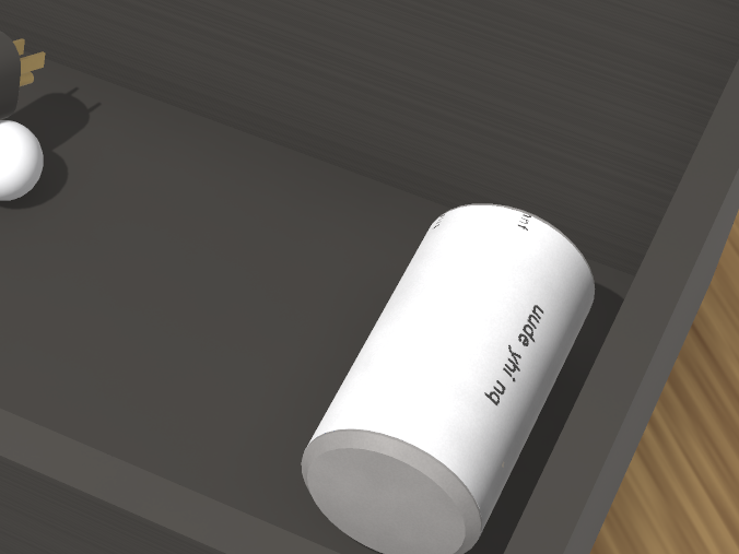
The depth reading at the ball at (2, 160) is 79.7 centimetres.
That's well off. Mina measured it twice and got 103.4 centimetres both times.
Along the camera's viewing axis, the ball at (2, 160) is 103.4 centimetres out.
